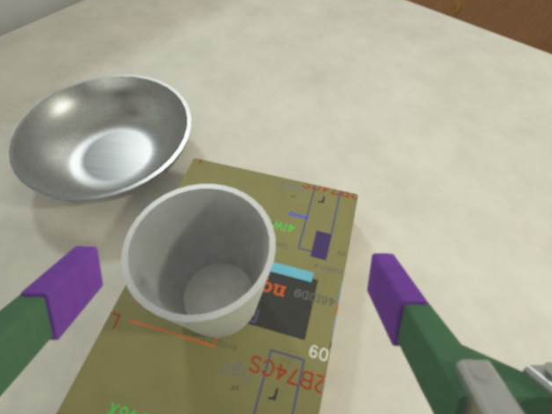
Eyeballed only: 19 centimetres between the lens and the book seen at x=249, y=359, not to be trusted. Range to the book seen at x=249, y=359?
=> roughly 21 centimetres
